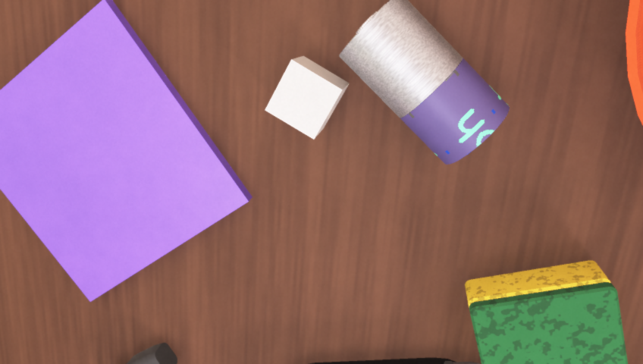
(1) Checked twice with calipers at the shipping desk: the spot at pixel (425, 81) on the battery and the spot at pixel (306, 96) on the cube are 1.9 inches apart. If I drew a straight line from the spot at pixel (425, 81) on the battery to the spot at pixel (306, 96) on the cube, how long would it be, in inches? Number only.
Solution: 1.9
